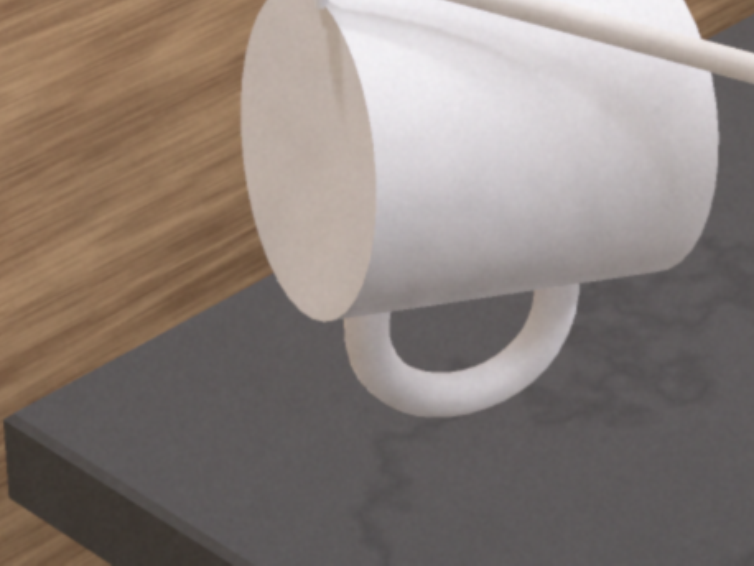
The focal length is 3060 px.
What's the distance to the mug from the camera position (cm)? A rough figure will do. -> 62 cm.
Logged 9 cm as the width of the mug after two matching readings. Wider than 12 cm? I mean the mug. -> No.
